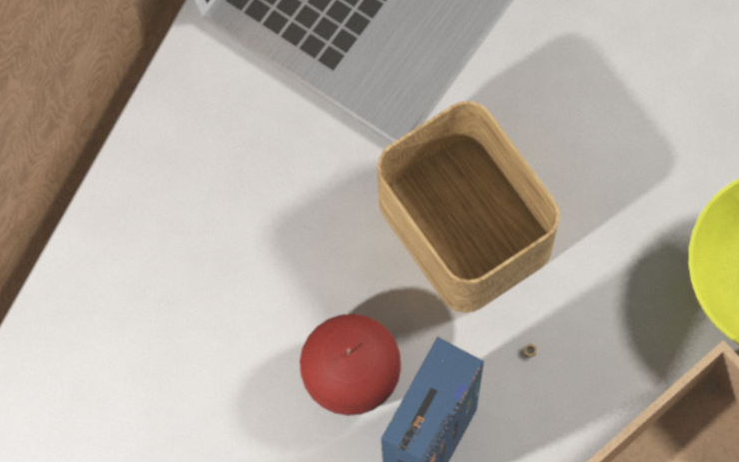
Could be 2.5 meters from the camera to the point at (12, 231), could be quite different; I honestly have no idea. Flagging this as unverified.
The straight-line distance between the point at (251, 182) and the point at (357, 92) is 0.1 meters.
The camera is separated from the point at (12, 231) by 1.7 meters.
